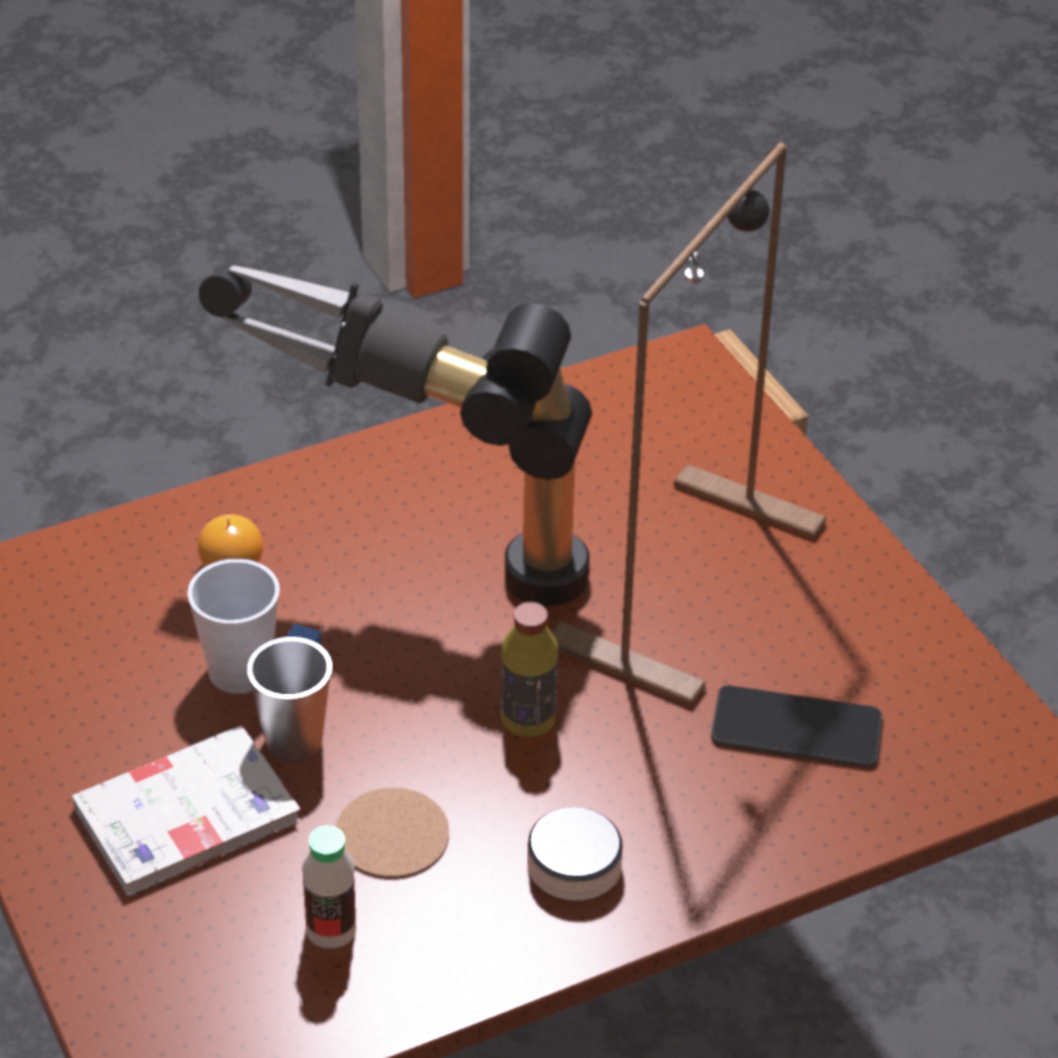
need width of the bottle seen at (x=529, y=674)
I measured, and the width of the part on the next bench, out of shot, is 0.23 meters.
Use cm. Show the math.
Depth ≈ 242.8 cm
Endpoints: (503, 668), (556, 670)
Size in the image = √((556 − 503)² + (670 − 668)²) = 53 px
Focal length ≈ 2620 px
True size = depth × size in the image ÷ focal length = 242.8 × 53 ÷ 2620 = 4.9 cm
